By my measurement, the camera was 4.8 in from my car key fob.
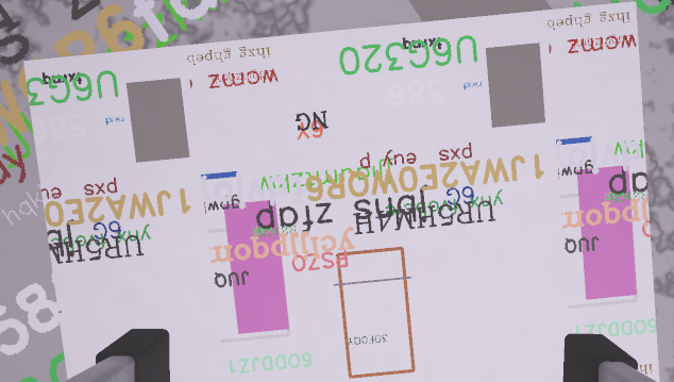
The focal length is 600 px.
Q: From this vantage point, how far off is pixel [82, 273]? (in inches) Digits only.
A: 8.4
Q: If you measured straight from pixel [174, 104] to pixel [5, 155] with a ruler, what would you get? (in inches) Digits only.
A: 2.4
